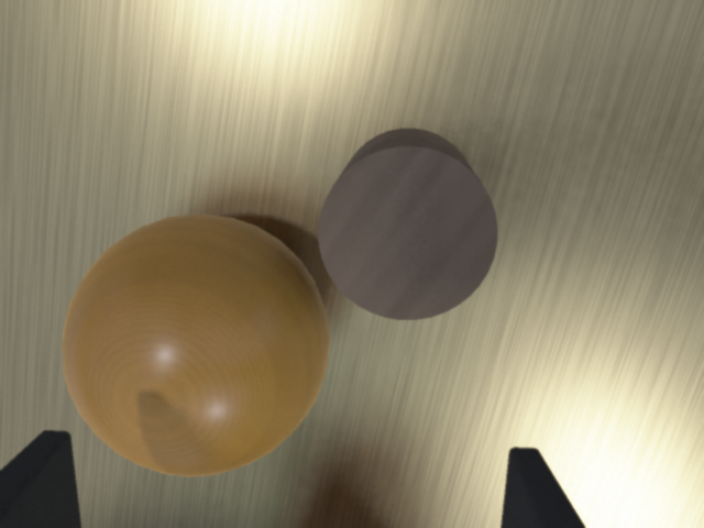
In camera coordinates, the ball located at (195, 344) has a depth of 11.5 cm.
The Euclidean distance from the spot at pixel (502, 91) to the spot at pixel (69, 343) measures 10.8 cm.
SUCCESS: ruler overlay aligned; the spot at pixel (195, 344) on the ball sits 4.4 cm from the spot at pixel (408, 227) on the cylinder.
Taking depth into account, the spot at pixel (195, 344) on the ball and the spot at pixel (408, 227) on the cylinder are 4.4 cm apart.
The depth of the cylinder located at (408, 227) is 11.8 cm.
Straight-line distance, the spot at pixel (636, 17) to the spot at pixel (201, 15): 9.8 cm.
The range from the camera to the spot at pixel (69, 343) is 12.4 cm.
